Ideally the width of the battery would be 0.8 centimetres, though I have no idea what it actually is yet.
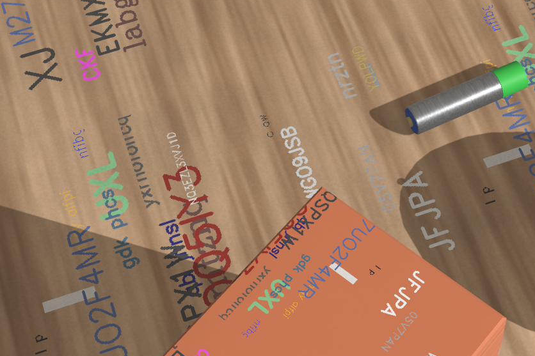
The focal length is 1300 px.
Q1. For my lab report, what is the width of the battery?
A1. 1 centimetre

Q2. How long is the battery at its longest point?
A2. 4.6 centimetres

